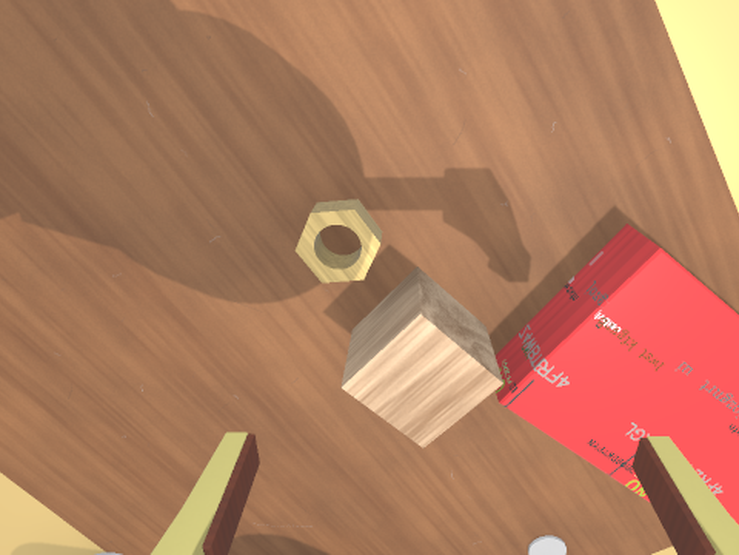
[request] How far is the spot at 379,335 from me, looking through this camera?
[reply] About 6.5 inches from the camera.
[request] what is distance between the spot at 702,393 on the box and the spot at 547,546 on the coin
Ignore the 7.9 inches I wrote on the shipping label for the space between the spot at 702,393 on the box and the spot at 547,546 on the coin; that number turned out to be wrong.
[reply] Just about 4.8 inches.
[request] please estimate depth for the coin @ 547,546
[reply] Around 9.3 inches.
